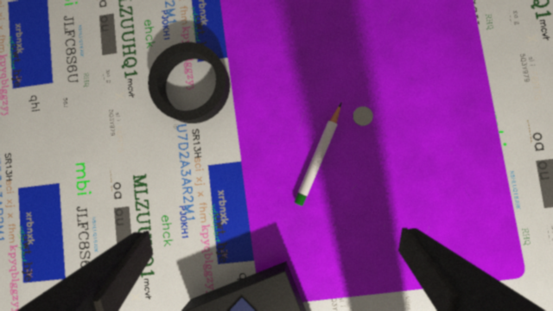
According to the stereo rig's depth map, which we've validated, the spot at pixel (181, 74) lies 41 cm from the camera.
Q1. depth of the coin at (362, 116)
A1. 38.4 cm

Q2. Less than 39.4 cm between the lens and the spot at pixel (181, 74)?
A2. no

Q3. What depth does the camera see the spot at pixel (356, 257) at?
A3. 37.6 cm

